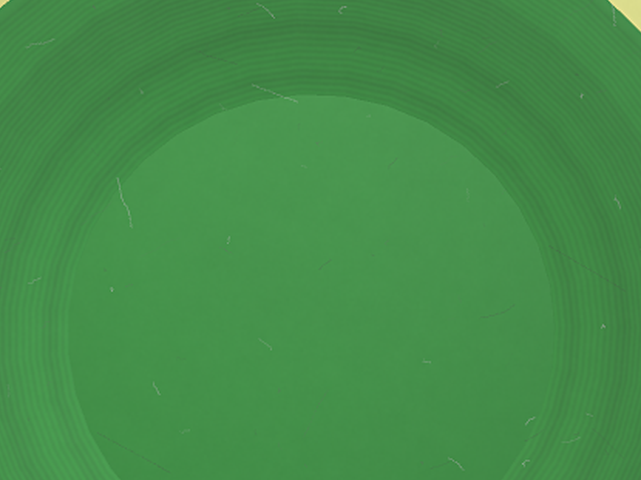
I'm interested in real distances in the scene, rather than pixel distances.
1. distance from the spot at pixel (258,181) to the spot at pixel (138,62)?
Approx. 51 millimetres.
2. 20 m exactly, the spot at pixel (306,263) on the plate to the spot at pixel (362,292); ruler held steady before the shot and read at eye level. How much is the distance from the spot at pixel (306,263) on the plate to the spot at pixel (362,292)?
It looks closer to 20 millimetres, so I'd double-check that 20 m.
